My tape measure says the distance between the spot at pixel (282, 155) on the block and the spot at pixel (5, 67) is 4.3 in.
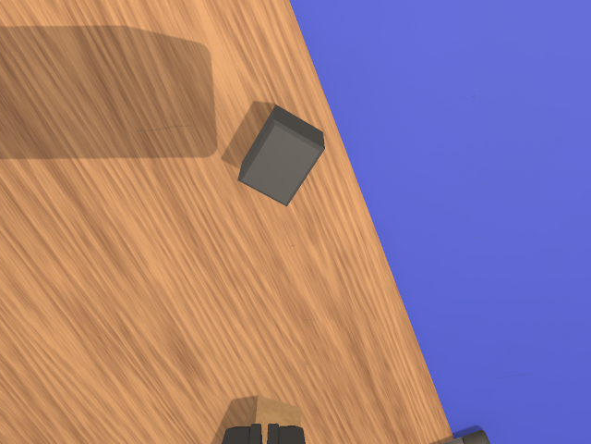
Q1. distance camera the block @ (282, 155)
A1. The camera is separated from the block @ (282, 155) by 7.9 in.

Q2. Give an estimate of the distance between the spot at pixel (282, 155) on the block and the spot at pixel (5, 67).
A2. The spot at pixel (282, 155) on the block and the spot at pixel (5, 67) are 4.3 in apart.

